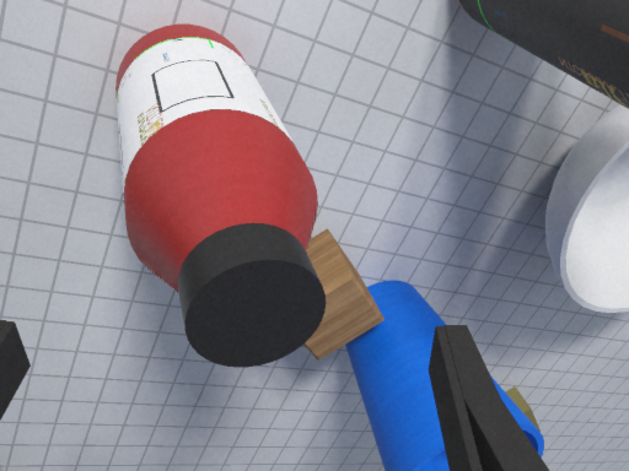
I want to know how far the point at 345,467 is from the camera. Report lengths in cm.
Approx. 40.1 centimetres.
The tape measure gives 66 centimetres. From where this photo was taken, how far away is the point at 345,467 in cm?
66 centimetres.
